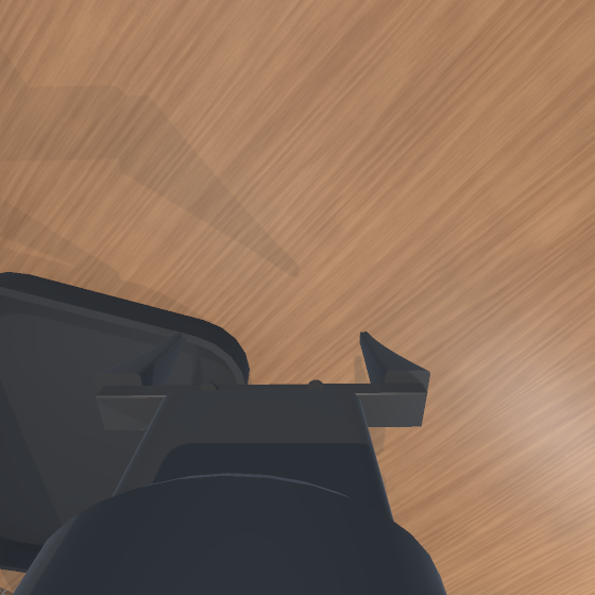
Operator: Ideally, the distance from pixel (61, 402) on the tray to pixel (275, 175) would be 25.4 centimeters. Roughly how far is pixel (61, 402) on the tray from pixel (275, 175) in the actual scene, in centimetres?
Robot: 16.8 centimetres
